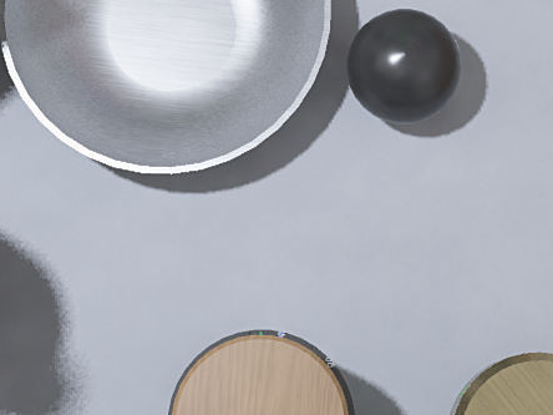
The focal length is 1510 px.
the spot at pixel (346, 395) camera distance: 66.8 centimeters
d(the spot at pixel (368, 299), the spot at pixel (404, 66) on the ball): 12.1 centimeters
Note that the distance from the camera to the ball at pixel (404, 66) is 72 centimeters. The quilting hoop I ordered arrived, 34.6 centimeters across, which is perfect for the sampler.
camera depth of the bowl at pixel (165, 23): 78 centimeters
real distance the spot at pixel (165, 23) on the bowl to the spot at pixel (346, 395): 22.6 centimeters
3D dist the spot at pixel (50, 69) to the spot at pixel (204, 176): 9.5 centimeters
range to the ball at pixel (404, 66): 72 centimeters
